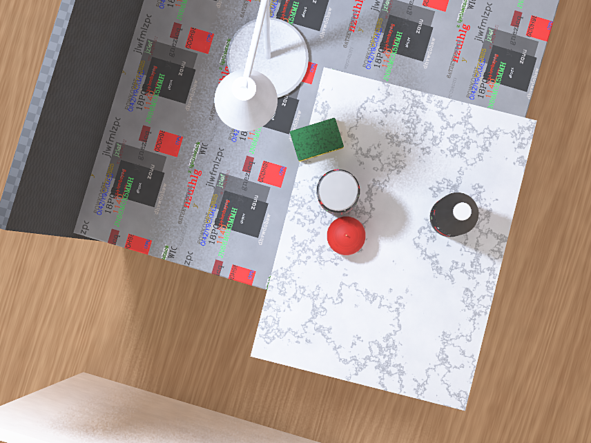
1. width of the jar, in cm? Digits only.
8
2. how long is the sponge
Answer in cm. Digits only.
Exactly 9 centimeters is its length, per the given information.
9
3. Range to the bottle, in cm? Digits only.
271
